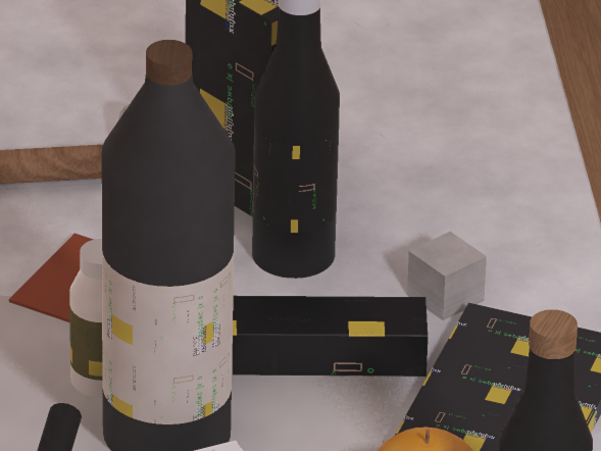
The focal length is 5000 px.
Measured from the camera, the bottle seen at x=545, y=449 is 3.2m away.
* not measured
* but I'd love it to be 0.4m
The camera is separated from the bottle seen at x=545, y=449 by 3.2m.
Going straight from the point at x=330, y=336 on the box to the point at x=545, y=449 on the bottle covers 0.3m.
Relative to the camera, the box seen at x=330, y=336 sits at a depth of 3.5m.
